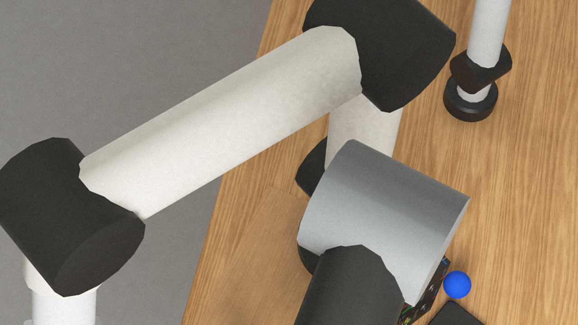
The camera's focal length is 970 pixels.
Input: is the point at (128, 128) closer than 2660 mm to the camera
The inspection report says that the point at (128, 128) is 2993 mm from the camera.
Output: No
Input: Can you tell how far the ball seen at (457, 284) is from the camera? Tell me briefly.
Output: 1653 mm.
